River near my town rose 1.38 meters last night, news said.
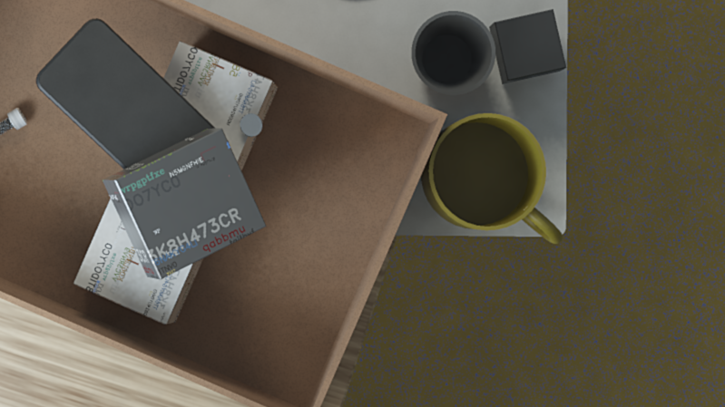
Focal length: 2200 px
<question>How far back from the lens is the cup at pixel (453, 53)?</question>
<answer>~1.77 meters</answer>
